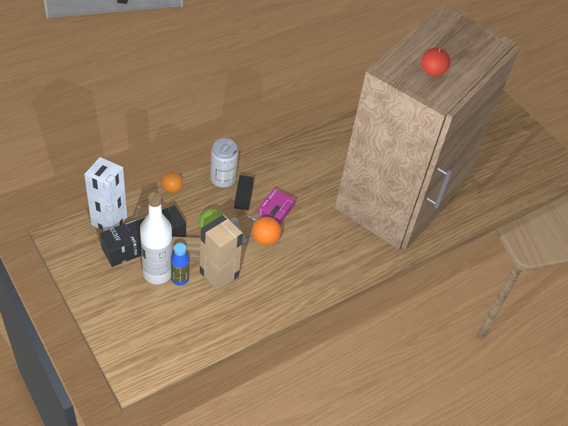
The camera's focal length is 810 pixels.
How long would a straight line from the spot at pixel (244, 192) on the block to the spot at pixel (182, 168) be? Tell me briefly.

Straight line: 1 metre.

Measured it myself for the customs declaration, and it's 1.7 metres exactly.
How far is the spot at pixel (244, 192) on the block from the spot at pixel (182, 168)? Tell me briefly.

From what you told me, 1.7 metres.

